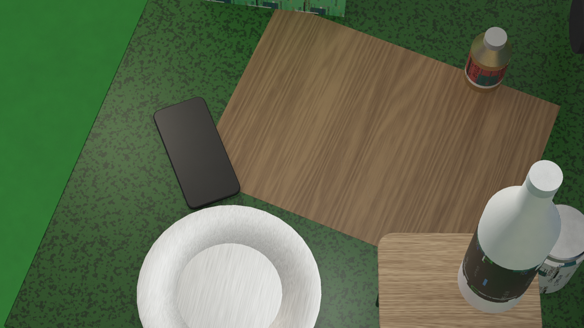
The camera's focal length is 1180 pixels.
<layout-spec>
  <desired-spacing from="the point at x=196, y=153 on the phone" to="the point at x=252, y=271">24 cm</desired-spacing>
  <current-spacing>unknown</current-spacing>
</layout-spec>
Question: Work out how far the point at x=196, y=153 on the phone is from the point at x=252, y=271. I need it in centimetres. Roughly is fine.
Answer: roughly 19 cm

